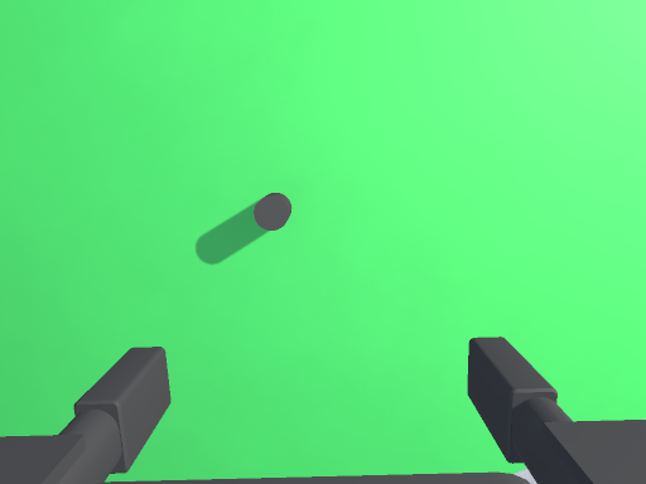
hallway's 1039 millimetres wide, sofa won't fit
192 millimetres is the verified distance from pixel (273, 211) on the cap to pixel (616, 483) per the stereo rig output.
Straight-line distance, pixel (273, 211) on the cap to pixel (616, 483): 192 millimetres.
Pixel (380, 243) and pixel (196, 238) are 112 millimetres apart.
